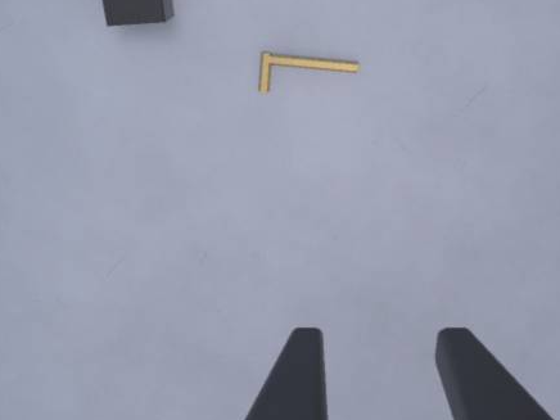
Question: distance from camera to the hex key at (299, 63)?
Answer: Somewhere near 35.1 cm.

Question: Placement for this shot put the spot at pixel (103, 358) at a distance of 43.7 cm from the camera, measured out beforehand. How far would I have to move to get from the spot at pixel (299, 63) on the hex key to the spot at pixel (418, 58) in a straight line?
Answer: I get 6.7 cm.

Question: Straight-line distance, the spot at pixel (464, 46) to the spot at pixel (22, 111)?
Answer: I get 25.5 cm.

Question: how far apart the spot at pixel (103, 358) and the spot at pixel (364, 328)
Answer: I get 18.3 cm.

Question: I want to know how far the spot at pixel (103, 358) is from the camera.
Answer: It's 43.7 cm away.

